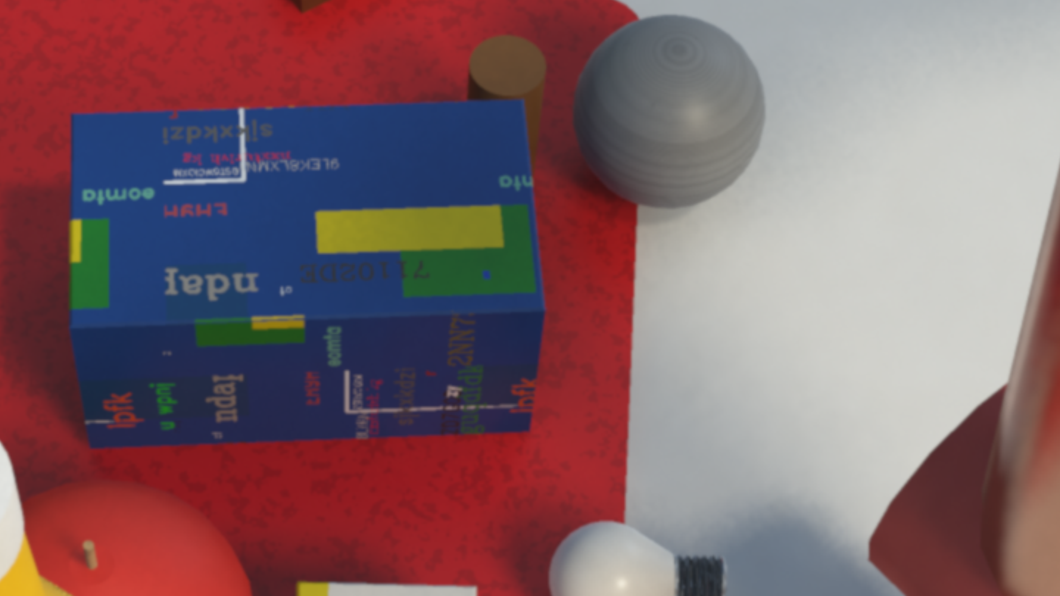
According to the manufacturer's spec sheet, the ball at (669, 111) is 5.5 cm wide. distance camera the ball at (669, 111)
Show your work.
Physical size ~ 5.5 cm, as given
Opposite edges: (601, 179), (737, 43)
Size in the image = sqrt((737 - 601)**2 + (179 - 43)**2) = 192 px
Focal length ~ 2510 px
Depth = focal length * physical size / size in the image = 2510 * 5.5 / 192 = 71.9 cm
